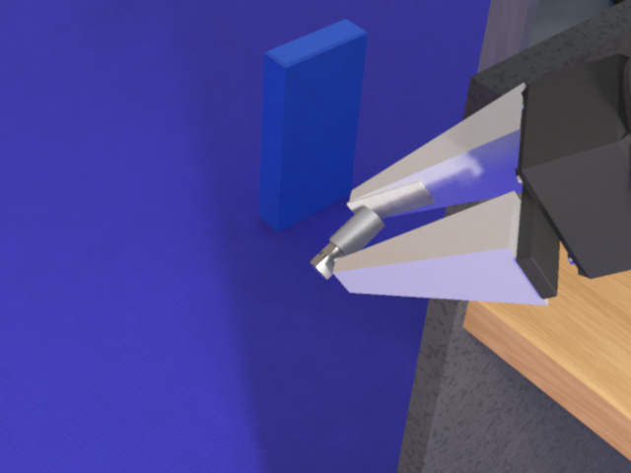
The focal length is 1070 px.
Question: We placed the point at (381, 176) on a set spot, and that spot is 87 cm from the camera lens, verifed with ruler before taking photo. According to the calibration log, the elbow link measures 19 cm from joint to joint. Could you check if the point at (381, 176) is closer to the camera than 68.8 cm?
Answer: no

